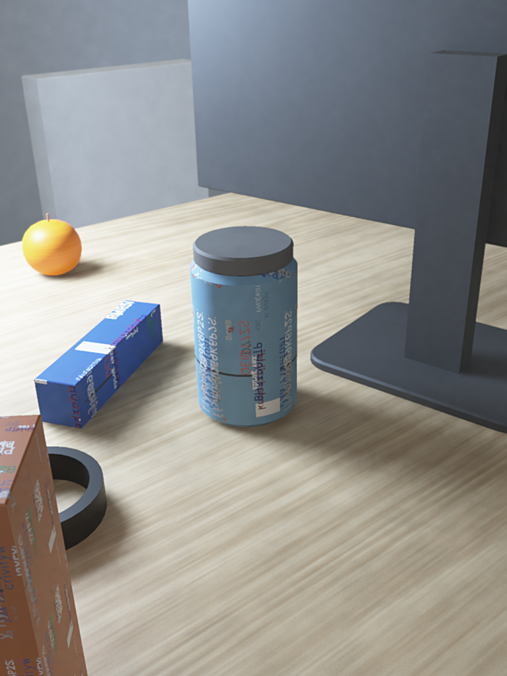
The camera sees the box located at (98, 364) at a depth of 630 millimetres.
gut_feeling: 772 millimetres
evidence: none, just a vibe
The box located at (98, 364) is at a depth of 630 millimetres.
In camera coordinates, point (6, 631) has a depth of 292 millimetres.
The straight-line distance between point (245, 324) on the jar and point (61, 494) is 186 millimetres.
